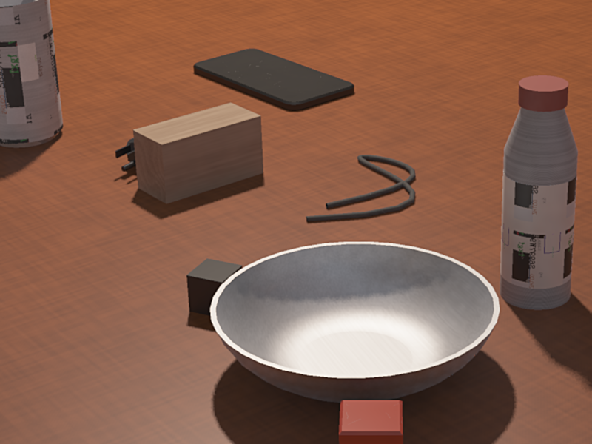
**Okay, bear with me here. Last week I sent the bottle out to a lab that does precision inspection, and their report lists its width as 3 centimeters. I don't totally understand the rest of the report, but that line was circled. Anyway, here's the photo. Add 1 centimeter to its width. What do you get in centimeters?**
4 centimeters.

